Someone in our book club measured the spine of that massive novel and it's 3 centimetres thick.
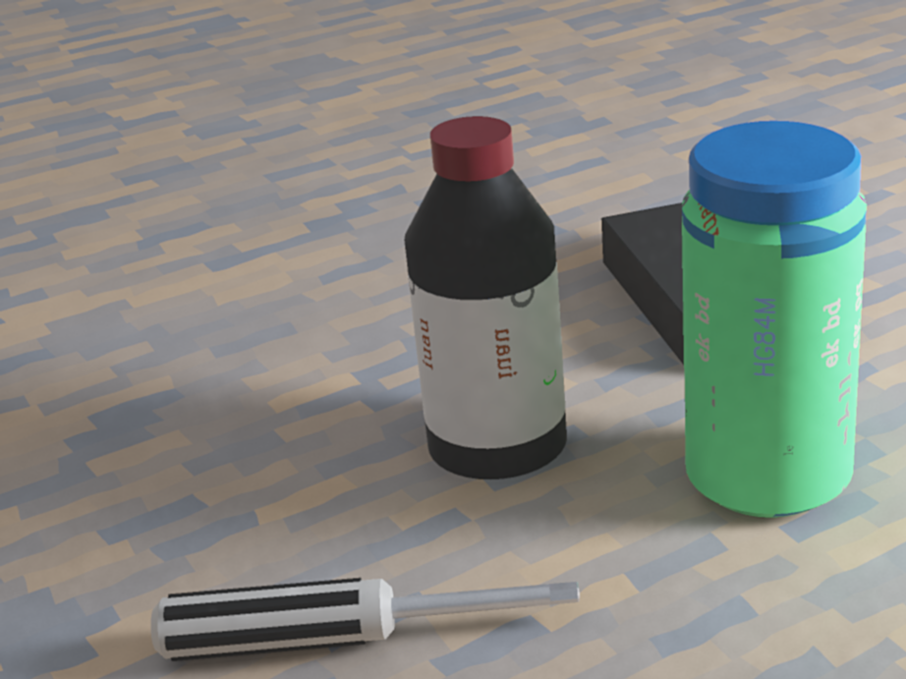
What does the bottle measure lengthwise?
14.2 centimetres end to end.
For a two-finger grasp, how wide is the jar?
I'd put it at 6.3 centimetres.
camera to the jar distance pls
It's about 54.5 centimetres away.
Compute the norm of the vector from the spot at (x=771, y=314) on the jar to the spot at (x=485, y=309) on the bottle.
Just about 10.9 centimetres.
